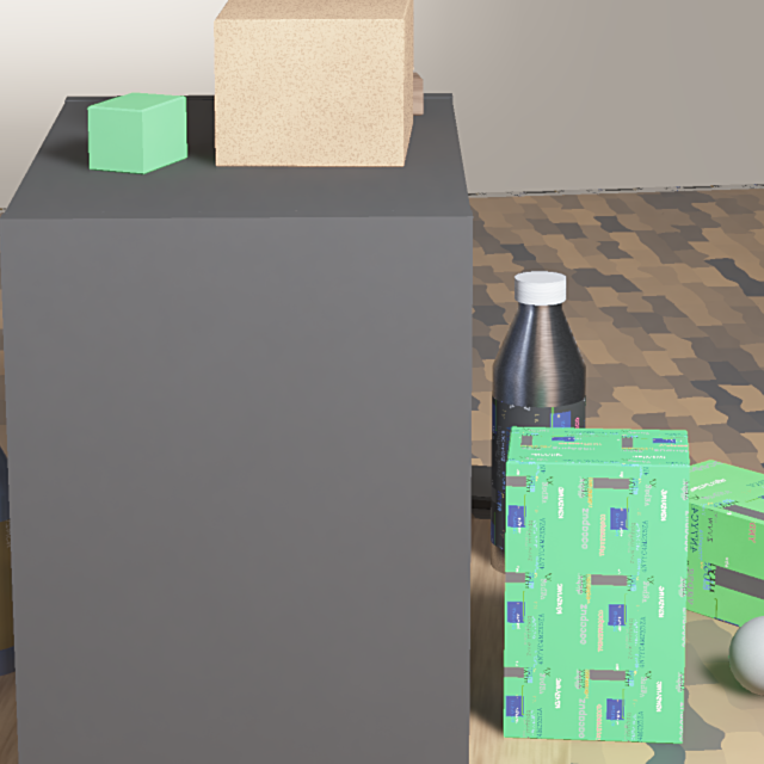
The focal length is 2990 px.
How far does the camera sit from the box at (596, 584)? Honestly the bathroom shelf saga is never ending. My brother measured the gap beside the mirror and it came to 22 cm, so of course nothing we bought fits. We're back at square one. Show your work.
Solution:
Actual span ≈ 9.0 cm
Edge pixels: (505, 583), (685, 587)
Span in pixels = √((685 − 505)² + (587 − 583)²) = 180 px
Distance from the camera = focal length × actual span ÷ span in pixels = 2990 × 9.0 ÷ 180 = 149.5 cm
